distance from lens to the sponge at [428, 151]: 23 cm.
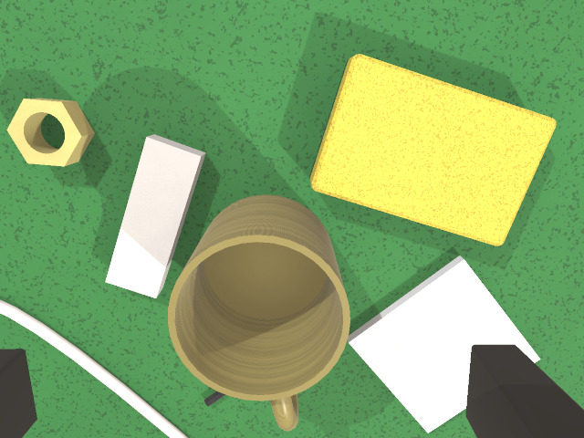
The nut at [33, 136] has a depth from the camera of 24.3 cm.
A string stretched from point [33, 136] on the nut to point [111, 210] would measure 5.4 cm.
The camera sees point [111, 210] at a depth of 26.3 cm.
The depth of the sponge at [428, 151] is 23 cm.
